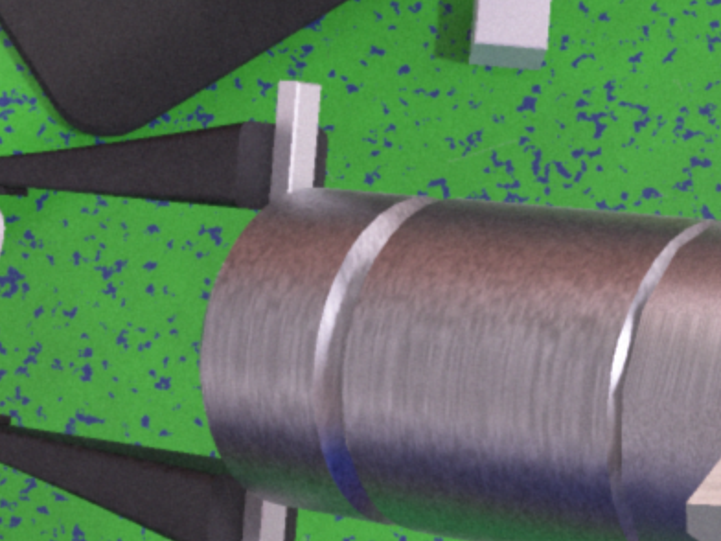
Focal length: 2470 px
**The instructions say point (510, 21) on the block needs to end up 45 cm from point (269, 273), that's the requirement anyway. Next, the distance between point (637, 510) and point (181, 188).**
14.2 cm.

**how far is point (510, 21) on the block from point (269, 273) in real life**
49.6 cm.

